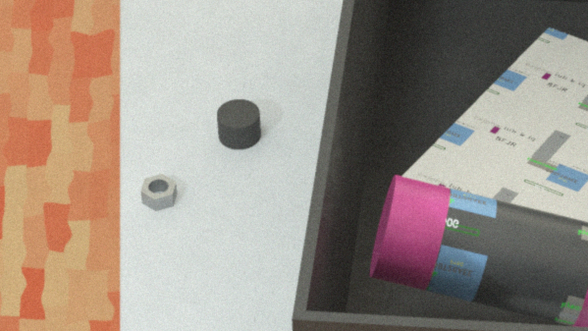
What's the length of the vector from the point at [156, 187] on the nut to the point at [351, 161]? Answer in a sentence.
I get 20 centimeters.
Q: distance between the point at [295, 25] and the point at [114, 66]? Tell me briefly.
About 116 centimeters, straight-line.
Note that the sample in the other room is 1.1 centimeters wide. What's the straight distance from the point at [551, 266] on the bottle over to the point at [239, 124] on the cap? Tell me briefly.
Just about 38 centimeters.
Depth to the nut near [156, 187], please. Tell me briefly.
Roughly 226 centimeters.
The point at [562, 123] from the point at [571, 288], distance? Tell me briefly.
Somewhere around 27 centimeters.
